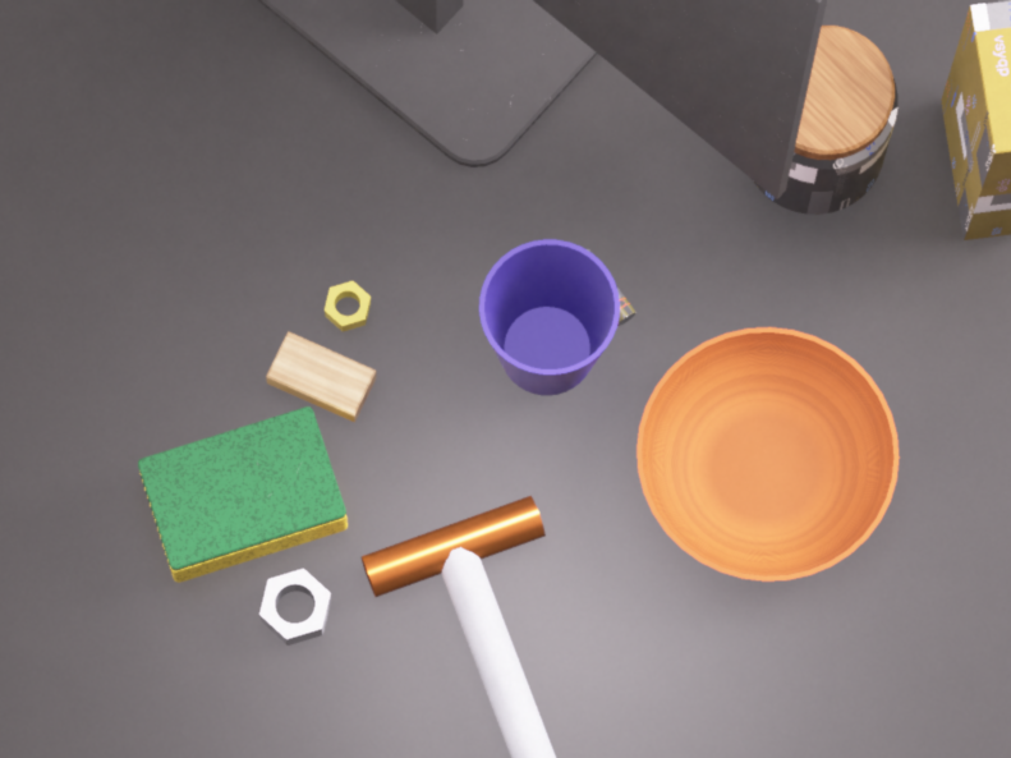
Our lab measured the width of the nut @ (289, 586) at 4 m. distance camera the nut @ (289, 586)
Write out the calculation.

4 m can't be right, so I'll go by the picture.
Physical span ~ 4.3 cm
Edge pixels: (261, 617), (330, 597)
Span in pixels = sqrt((330 - 261)**2 + (617 - 597)**2) = 72 px
Focal length ~ 4610 px
Distance from the camera = focal length * physical span / span in pixels = 4610 * 4.3 / 72 = 275.3 cm
